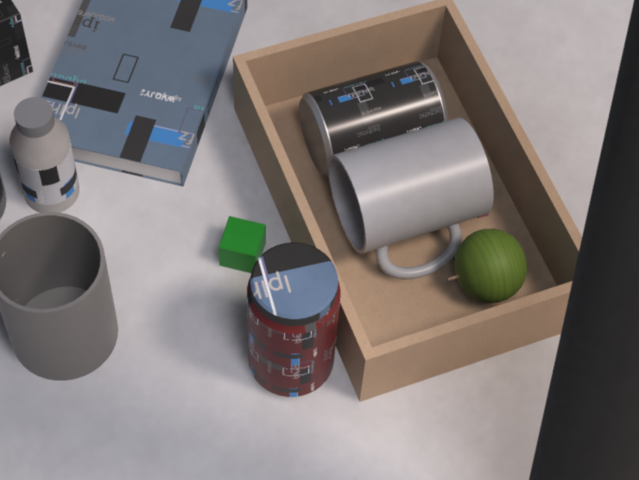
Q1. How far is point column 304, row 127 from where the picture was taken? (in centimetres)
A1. about 121.9 cm

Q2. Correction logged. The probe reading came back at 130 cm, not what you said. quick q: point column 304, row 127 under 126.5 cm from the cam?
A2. no

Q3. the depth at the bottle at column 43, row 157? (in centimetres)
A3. about 120.6 cm

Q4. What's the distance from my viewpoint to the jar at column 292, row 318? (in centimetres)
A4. about 107.5 cm

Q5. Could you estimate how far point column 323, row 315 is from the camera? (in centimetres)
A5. about 108.8 cm

